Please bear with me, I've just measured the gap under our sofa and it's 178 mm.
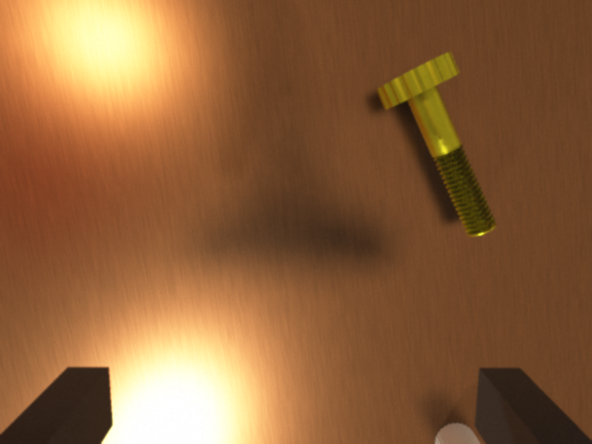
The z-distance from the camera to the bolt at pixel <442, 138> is 167 mm.
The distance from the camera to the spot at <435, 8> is 179 mm.
